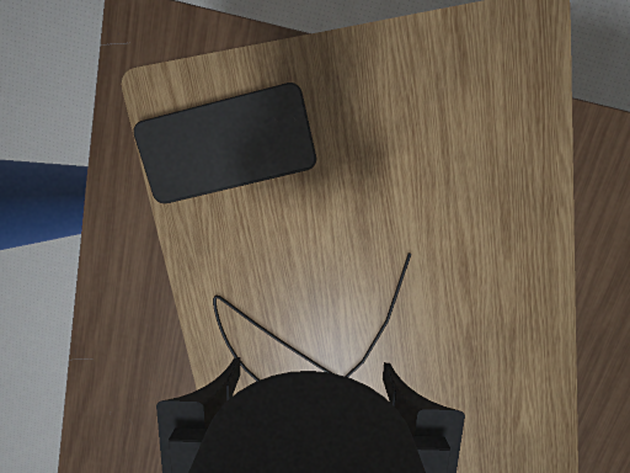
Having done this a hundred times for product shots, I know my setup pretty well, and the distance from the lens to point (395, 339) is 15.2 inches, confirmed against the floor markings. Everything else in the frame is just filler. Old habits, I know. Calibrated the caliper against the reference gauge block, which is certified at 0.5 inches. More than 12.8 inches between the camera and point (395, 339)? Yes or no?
Yes.

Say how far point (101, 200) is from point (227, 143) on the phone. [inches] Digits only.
7

